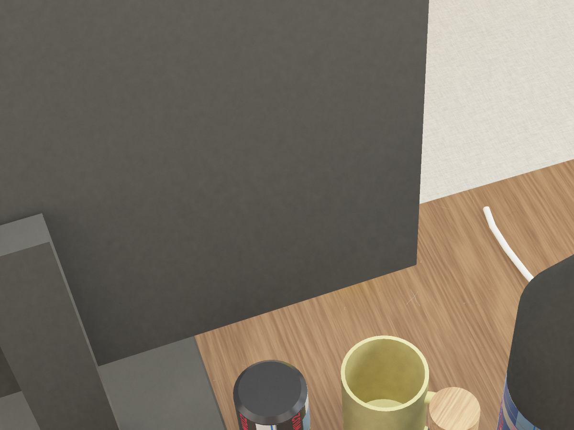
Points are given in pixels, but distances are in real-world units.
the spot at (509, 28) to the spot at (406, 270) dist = 169 cm
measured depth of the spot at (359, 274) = 87 cm
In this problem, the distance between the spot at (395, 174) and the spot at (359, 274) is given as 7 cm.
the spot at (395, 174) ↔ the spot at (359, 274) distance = 7 cm
